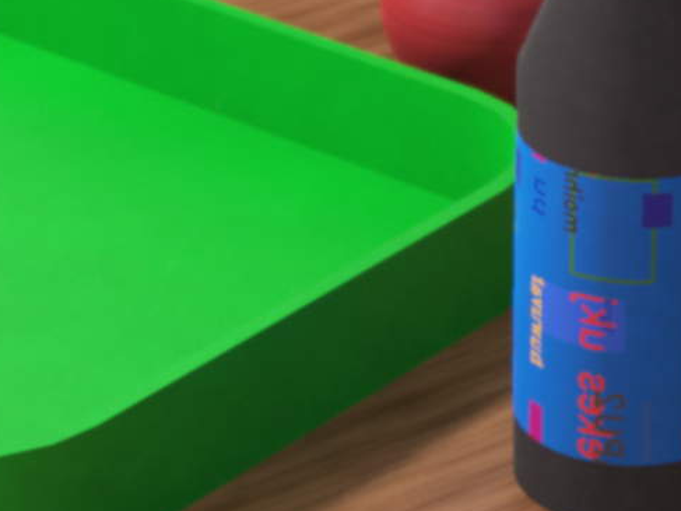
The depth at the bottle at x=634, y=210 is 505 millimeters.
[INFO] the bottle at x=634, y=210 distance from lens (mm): 505
